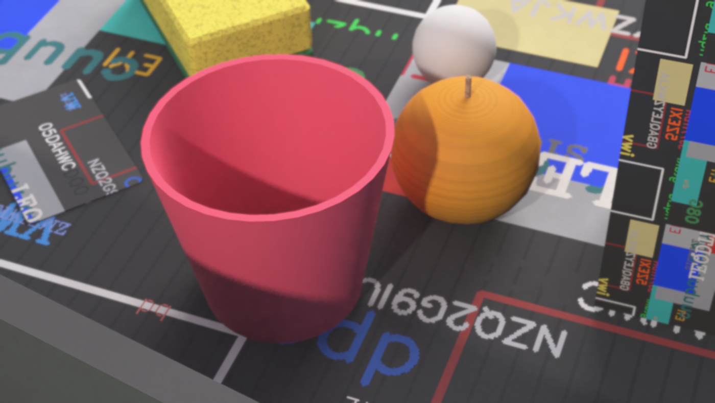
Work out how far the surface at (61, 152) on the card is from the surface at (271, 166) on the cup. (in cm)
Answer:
~11.8 cm
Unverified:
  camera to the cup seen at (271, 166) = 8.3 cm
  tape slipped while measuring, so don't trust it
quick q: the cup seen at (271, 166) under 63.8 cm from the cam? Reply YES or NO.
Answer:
YES
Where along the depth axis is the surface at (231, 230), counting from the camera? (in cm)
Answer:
~40.5 cm
